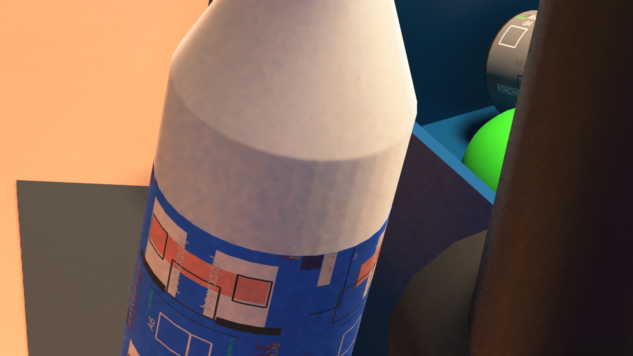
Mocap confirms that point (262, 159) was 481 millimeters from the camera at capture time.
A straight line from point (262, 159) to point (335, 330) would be 70 millimeters long.
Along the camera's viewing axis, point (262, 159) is 481 millimeters out.
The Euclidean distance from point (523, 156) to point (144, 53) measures 442 millimeters.
